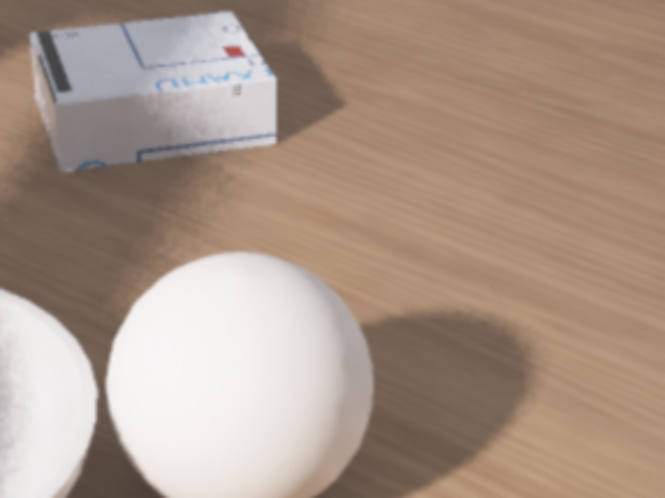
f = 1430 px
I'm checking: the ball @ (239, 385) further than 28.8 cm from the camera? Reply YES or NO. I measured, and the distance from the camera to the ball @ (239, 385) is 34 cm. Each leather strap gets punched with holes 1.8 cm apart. YES
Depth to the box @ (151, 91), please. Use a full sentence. Relative to the camera, the box @ (151, 91) sits at a depth of 53.5 cm.
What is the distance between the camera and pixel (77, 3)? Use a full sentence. The camera depth at pixel (77, 3) is 68.2 cm.
